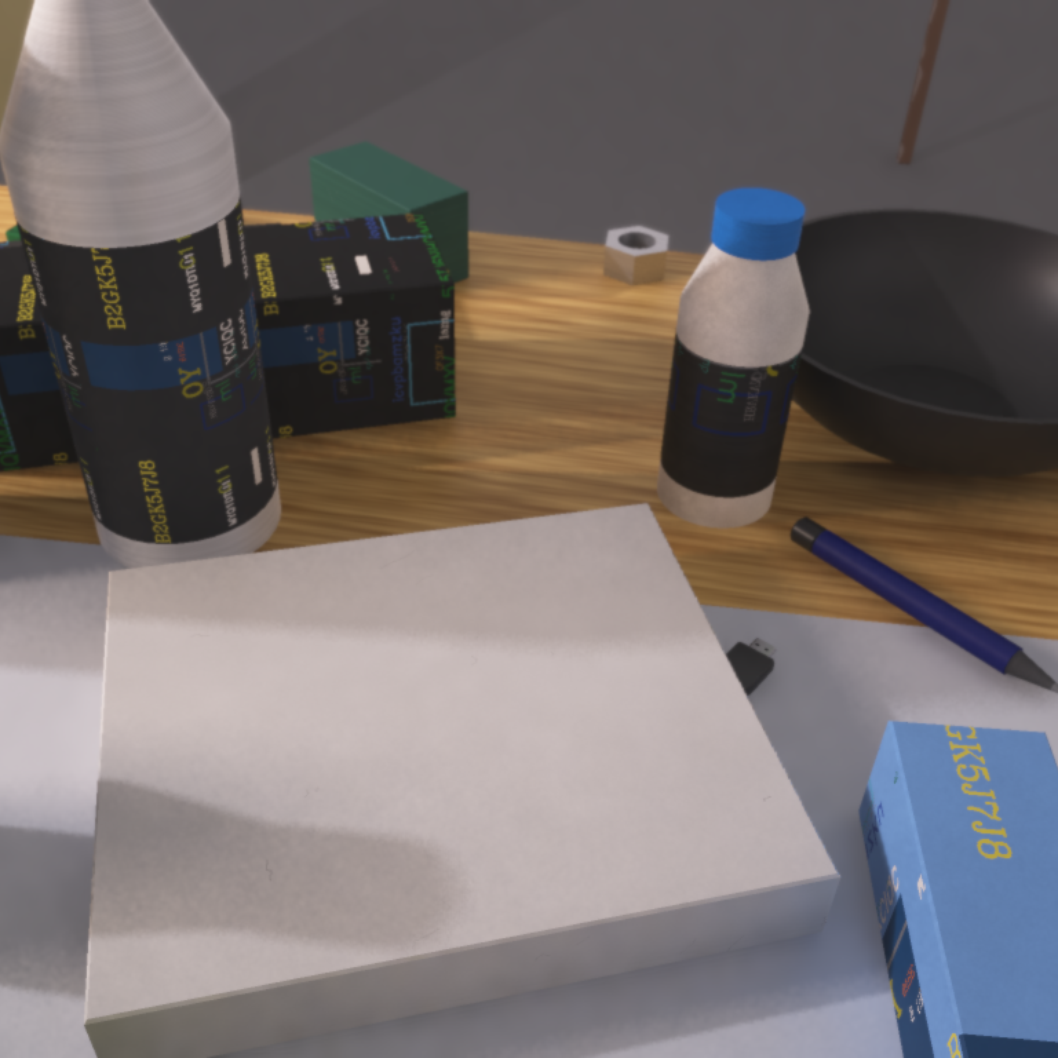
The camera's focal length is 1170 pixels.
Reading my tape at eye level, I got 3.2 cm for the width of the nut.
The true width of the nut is 3.2 cm.
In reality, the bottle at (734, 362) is 4.4 cm wide.
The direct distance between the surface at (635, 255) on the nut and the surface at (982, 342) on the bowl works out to 17.4 cm.
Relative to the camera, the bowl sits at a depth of 55.1 cm.
